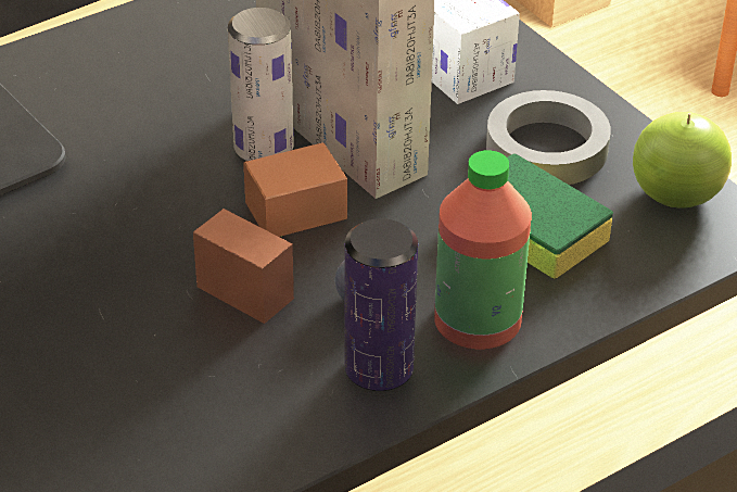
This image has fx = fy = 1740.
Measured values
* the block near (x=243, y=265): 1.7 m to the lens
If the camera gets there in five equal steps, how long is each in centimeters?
34 cm
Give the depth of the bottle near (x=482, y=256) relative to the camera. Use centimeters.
163 cm
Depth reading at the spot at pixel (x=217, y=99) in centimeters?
202 cm
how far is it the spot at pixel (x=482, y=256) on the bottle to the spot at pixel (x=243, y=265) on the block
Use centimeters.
24 cm
